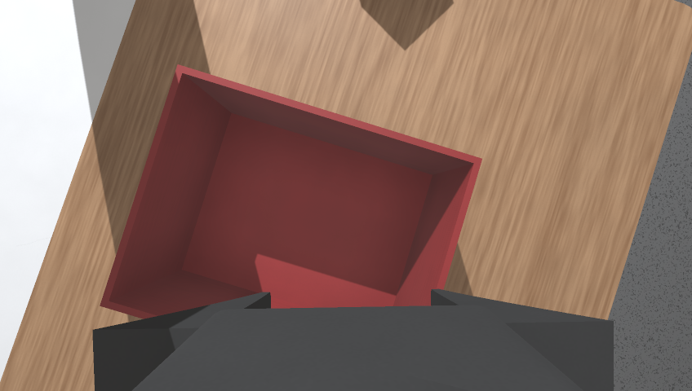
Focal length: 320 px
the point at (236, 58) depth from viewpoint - 23.4cm
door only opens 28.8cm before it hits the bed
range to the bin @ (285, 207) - 23cm
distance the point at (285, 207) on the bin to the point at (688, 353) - 131.1cm
